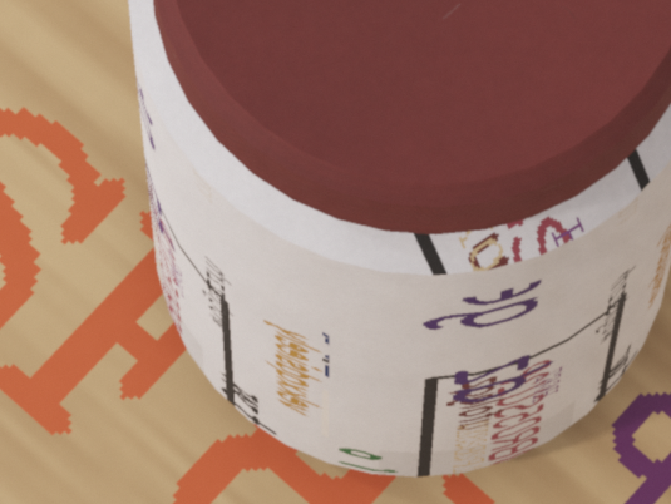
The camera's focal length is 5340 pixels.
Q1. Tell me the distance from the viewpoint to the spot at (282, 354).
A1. Depth: 0.646 m.

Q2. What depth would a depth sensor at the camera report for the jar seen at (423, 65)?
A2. The jar seen at (423, 65) sits about 0.58 m away.

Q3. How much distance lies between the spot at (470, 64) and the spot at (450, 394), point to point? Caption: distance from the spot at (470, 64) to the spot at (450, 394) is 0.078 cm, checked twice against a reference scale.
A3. About 0.078 m, going by the photo. Is 0.078 cm a typo?

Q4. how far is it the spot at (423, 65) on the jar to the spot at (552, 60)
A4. About 0.014 m apart.

